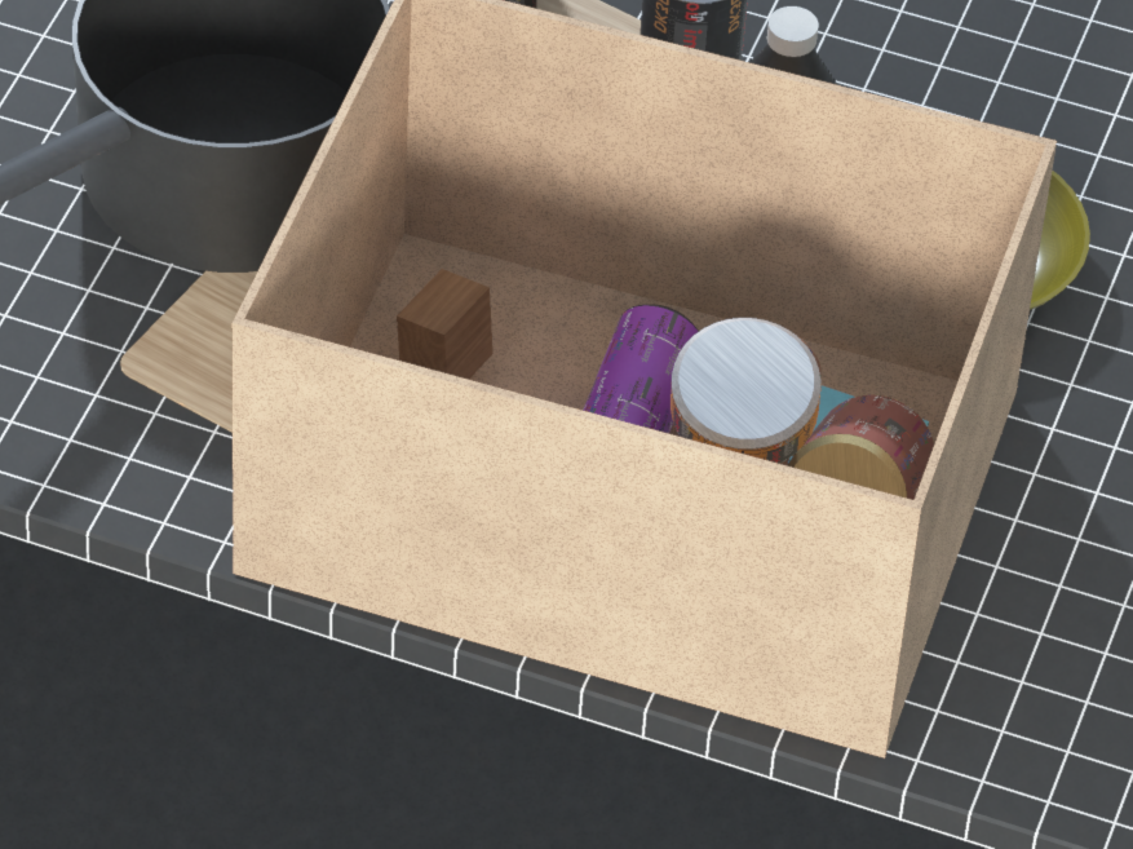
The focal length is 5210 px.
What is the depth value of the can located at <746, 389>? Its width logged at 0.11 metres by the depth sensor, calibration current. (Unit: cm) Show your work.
Real span = 11.0 cm (as stated)
Edges: (675, 366), (818, 404)
Span in pixels = sqrt((818 - 675)^2 + (404 - 366)^2) = 148 px
Distance from the camera = focal length * real span / span in pixels = 5210 * 11.0 / 148 = 387.2 cm
